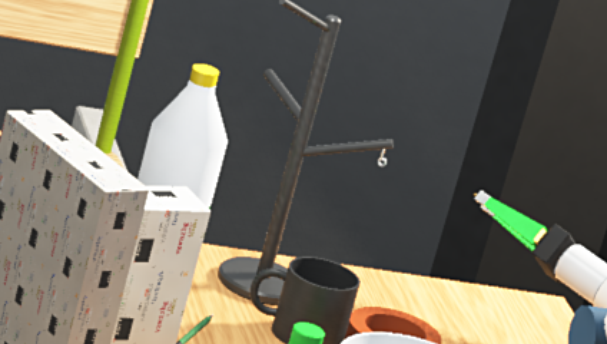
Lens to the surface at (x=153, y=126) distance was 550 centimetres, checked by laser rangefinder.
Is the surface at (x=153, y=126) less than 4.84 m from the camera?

Nope.

